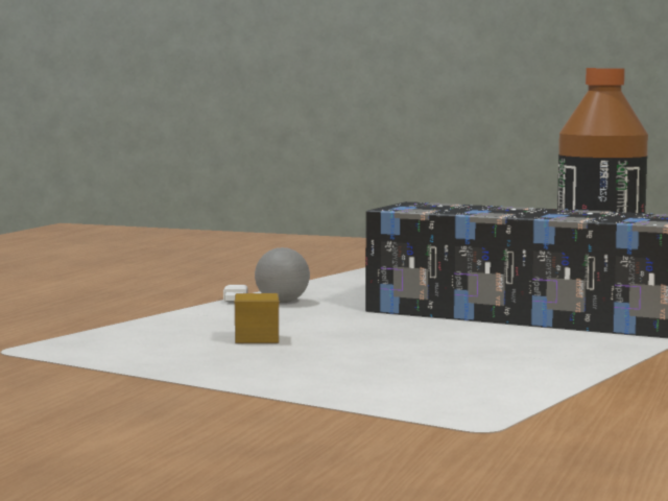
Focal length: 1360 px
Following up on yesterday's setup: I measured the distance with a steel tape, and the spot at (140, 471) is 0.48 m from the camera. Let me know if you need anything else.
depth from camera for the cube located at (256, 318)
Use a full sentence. The distance from the camera to the cube located at (256, 318) is 0.697 m.
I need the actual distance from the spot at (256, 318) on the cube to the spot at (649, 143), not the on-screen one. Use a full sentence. Taking depth into account, the spot at (256, 318) on the cube and the spot at (649, 143) are 3.107 m apart.
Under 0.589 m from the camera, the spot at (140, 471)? yes
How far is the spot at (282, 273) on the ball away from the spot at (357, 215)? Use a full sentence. Measured point to point, the spot at (282, 273) on the ball and the spot at (357, 215) are 2.909 m apart.
